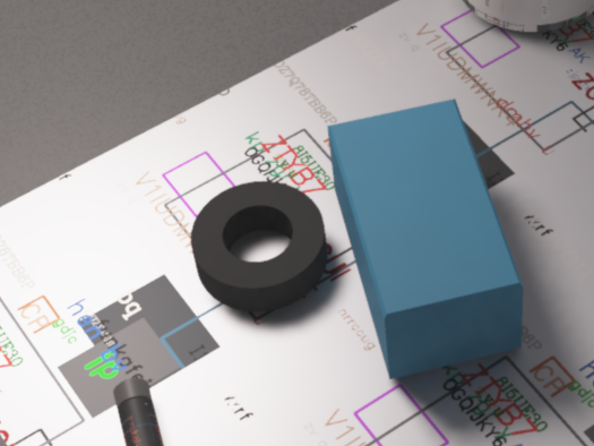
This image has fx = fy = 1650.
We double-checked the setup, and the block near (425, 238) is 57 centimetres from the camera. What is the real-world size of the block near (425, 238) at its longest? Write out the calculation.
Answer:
Distance from the camera = 57.0 cm (given)
Edge pixels: (392, 113), (464, 360)
Size in the image = √((464 − 392)² + (360 − 113)²) = 257 px
Real size = distance from the camera × size in the image / focal length = 57.0 × 257 / 1650 = 8.9 cm
